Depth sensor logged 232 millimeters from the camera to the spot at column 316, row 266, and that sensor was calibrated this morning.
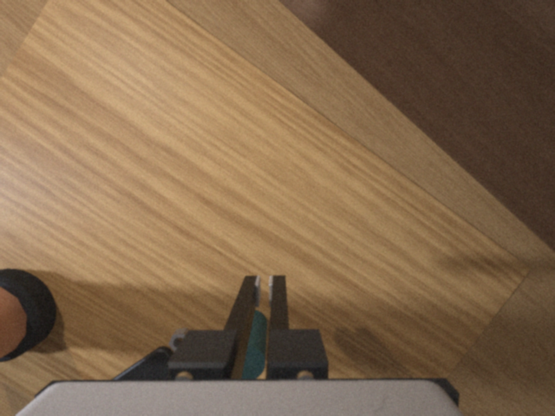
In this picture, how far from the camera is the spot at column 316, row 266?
232 millimeters
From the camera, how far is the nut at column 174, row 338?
224 millimeters
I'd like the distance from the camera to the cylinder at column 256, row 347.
179 millimeters
